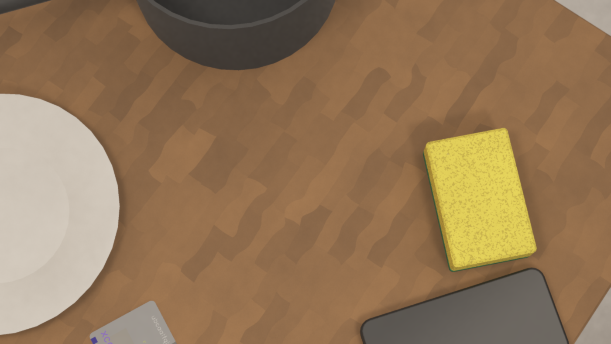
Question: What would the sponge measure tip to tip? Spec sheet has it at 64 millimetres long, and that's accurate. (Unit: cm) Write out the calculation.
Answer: Physical size = 6.4 cm (as stated)
No estimate is needed, so the answer is 6.4 cm.
